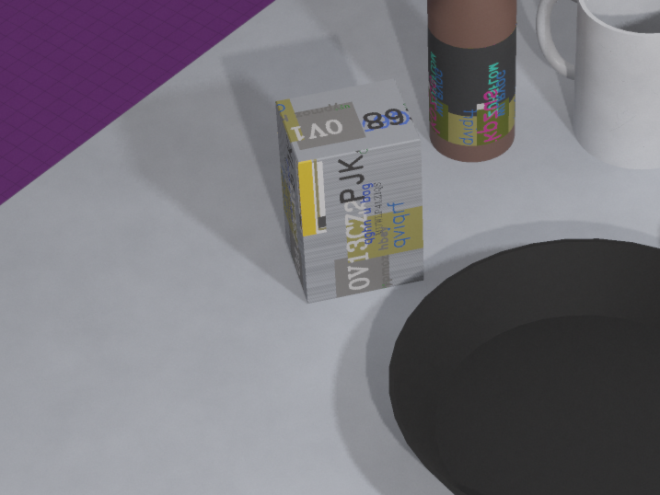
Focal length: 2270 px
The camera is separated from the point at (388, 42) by 165cm.
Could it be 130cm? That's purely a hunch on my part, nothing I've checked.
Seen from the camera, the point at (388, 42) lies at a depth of 165cm.
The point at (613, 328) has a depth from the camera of 143cm.
